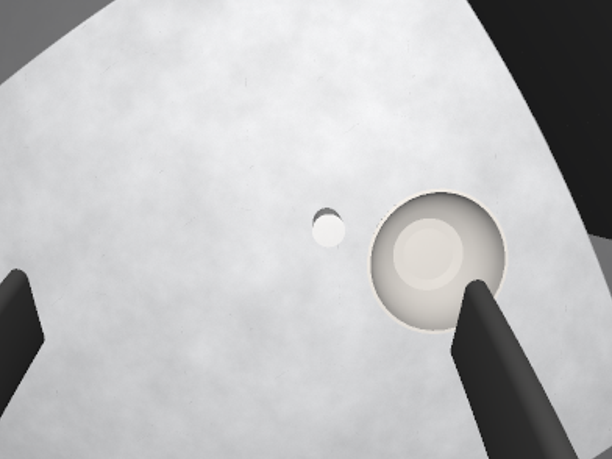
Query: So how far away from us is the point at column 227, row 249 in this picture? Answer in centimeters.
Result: I'd say 45.7 centimetres.
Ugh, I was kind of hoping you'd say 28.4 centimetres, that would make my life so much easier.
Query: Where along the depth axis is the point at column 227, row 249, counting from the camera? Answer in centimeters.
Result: Depth: 45.7 centimetres.
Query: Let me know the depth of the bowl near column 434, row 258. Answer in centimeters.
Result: It's about 44.9 centimetres away.
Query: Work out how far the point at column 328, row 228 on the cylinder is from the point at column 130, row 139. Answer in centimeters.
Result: Straight line: 20.8 centimetres.
